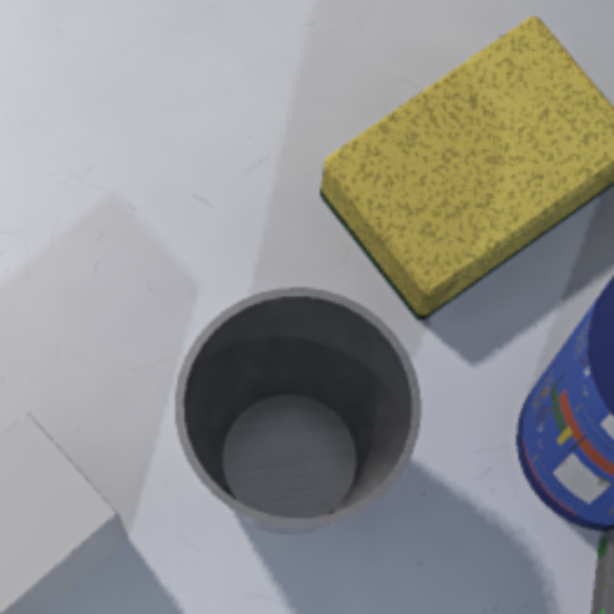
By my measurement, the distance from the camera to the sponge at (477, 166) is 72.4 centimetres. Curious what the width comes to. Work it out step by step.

Depth ≈ 72.4 cm (given)
Endpoints: (425, 90), (533, 242)
Span in pixels = √((533 - 425)² + (242 - 90)²) = 186 px
Focal length ≈ 1670 px
Real span = depth · span in pixels / focal length = 72.4 · 186 / 1670 = 8.1 cm
